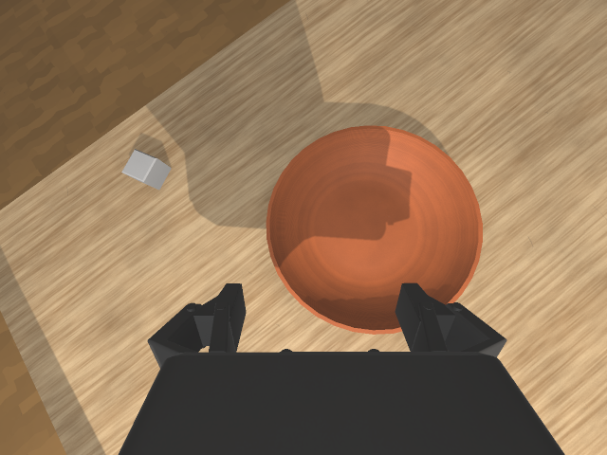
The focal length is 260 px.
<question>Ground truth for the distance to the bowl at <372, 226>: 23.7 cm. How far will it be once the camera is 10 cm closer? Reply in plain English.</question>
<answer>That would be 13.7 cm.</answer>
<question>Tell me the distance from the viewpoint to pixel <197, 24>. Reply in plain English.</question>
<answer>The distance from the camera to pixel <197, 24> is 122.4 cm.</answer>
